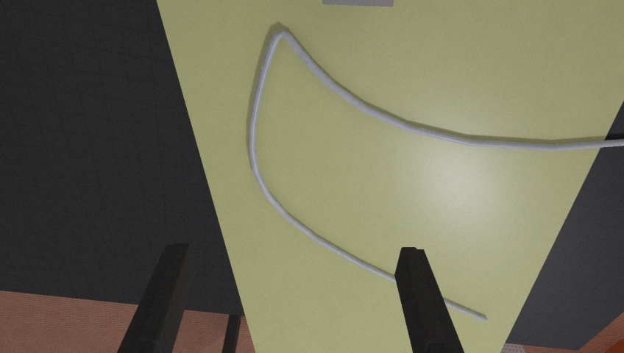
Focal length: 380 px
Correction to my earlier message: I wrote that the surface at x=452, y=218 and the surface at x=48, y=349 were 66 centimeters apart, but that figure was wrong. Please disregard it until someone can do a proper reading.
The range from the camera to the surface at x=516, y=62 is 22 centimeters.
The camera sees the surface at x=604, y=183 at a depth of 27.4 centimeters.
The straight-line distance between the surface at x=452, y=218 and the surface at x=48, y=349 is 261.2 centimeters.
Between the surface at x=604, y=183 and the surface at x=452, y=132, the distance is 12.6 centimeters.
